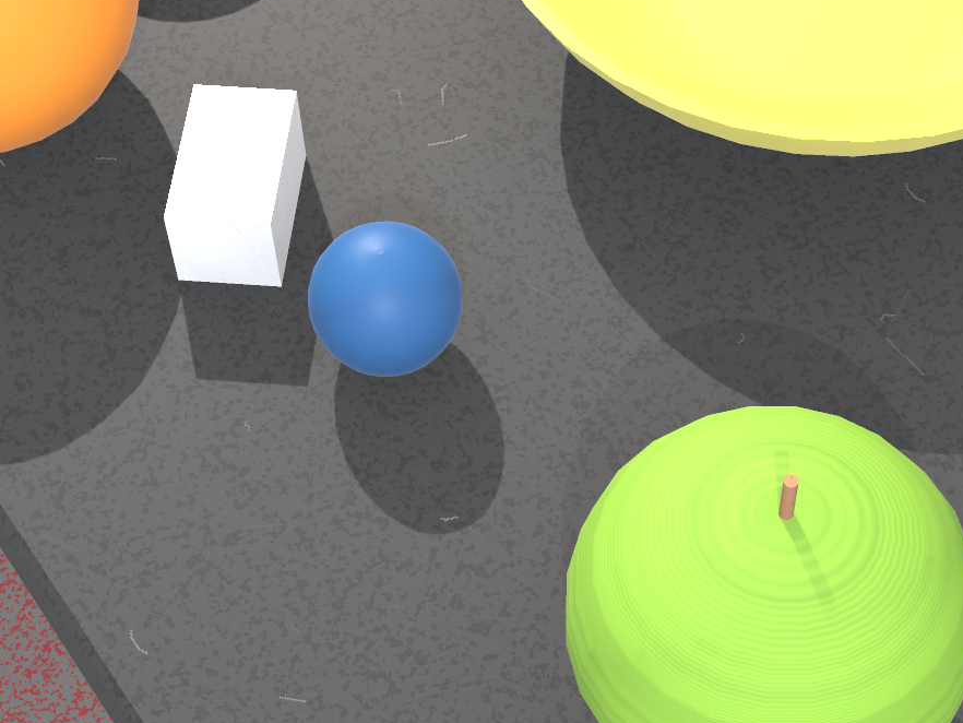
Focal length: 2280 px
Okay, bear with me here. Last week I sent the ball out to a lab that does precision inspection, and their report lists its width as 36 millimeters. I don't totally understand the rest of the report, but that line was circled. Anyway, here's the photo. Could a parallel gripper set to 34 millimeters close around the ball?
Nope.
